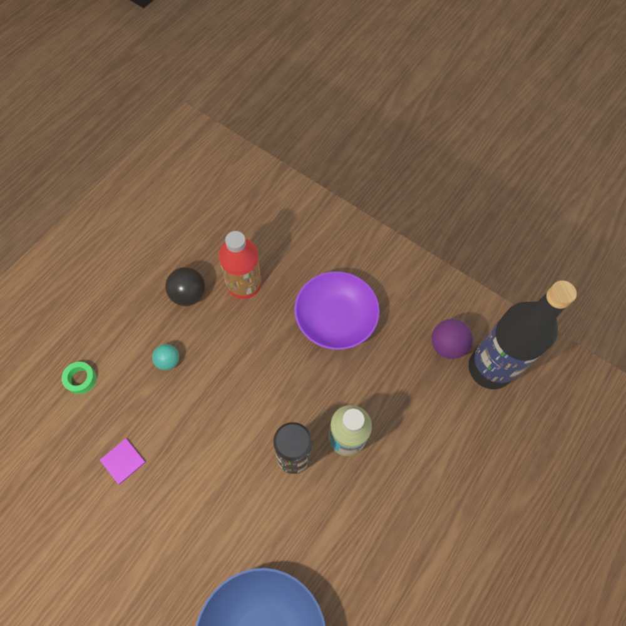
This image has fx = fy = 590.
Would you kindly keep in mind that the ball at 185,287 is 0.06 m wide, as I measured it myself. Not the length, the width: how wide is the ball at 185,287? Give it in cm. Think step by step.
Real span ~ 6.0 cm, as given
No estimate is needed, so the answer is 6.0 cm.
